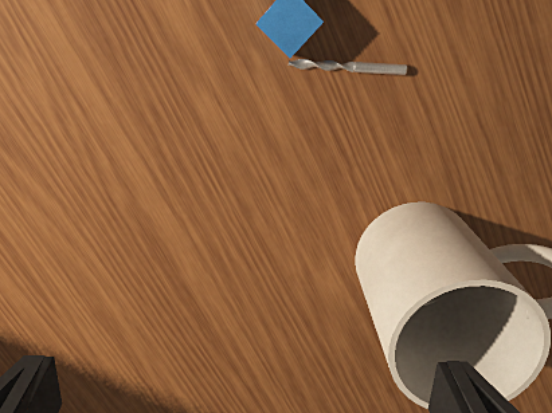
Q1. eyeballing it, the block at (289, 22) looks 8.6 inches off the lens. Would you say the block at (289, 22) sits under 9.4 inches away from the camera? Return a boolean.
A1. False

